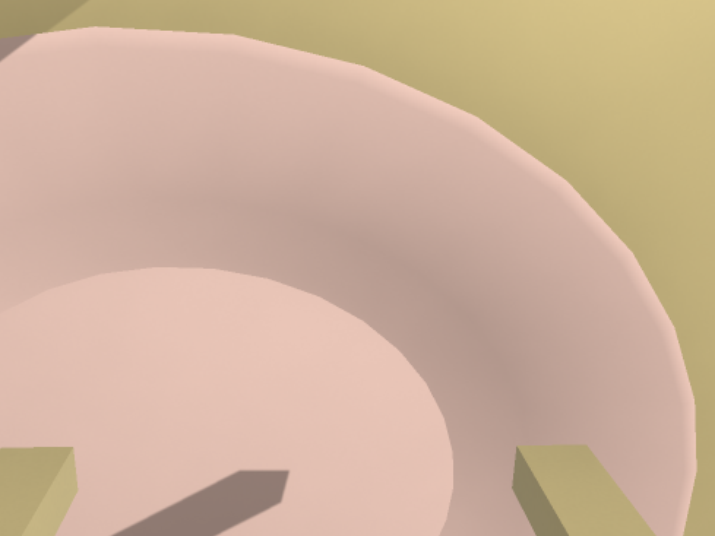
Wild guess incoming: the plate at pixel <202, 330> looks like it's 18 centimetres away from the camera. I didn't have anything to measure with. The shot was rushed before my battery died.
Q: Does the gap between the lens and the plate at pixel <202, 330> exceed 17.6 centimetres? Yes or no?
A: no
